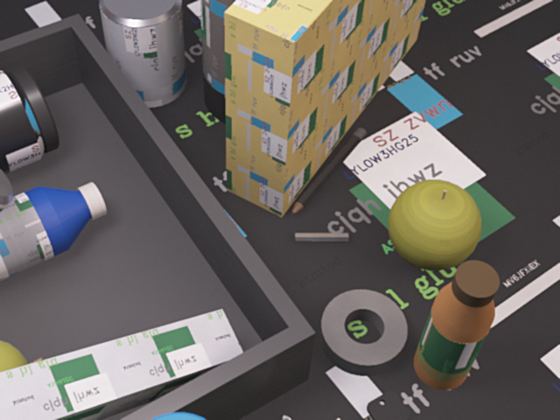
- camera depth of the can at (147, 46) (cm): 76
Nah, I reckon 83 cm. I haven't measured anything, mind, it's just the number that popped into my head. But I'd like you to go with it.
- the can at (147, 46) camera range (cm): 76
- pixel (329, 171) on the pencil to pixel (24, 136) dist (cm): 27
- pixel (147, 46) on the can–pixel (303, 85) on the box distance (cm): 19
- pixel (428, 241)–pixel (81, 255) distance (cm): 29
